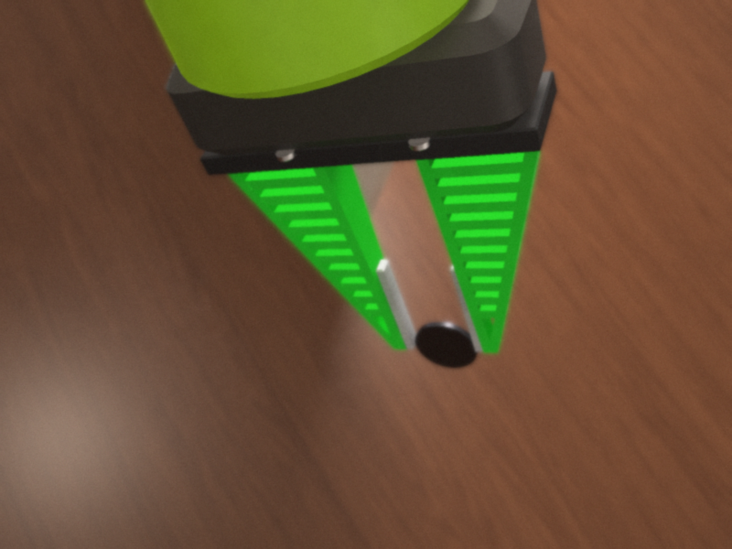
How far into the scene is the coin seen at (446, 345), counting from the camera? About 235 millimetres.
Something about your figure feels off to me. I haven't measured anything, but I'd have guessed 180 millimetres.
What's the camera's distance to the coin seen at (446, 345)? Roughly 235 millimetres from the viewpoint.
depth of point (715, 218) Approximately 1459 millimetres.
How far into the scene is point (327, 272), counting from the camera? 223 millimetres.
